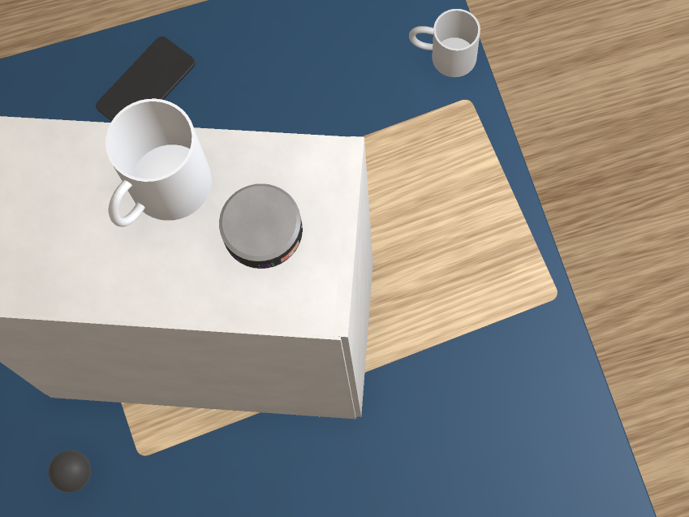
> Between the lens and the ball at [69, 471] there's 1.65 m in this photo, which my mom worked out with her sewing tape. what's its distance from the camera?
The depth is 1.65 m.
